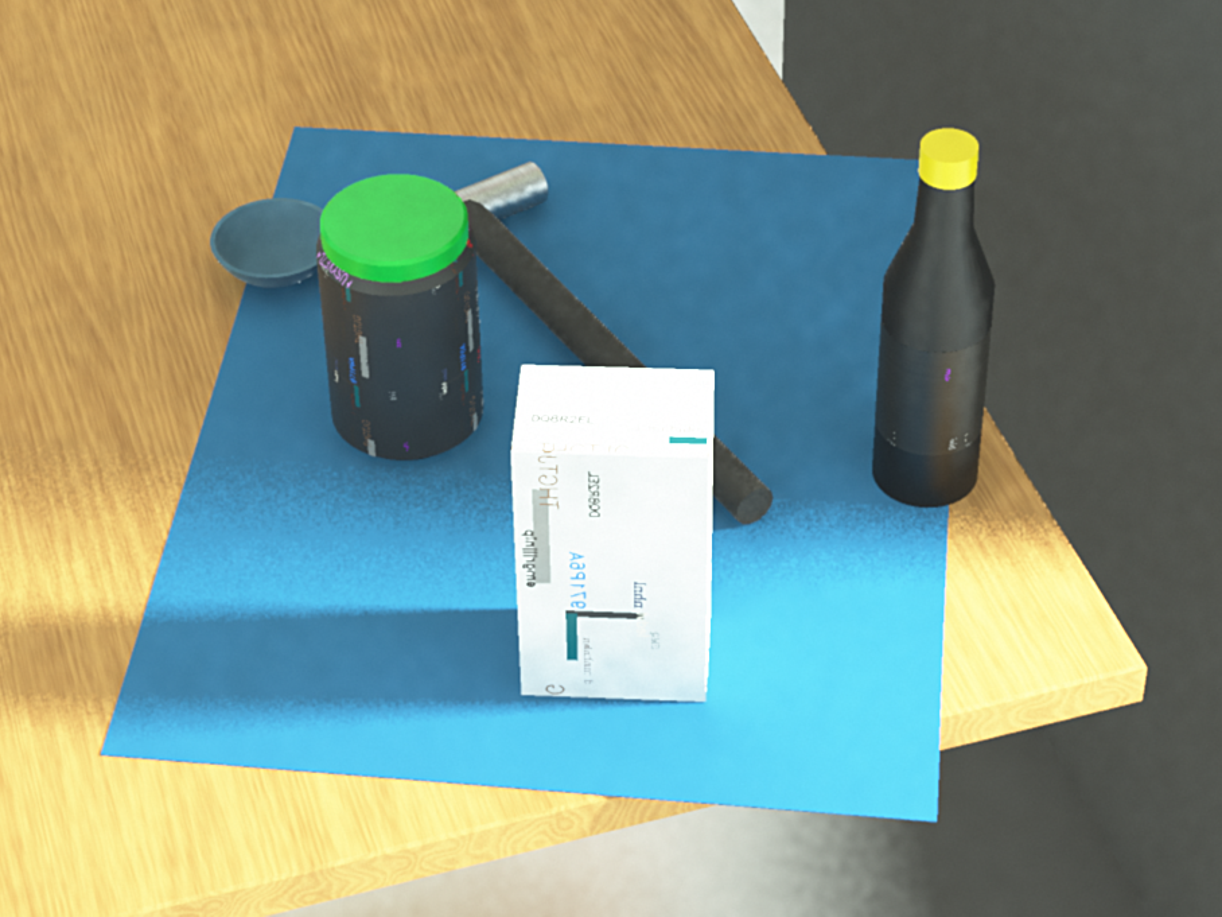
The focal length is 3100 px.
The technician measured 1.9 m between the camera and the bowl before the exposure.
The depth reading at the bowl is 1.9 m.
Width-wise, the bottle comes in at 0.06 m.
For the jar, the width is 0.08 m.
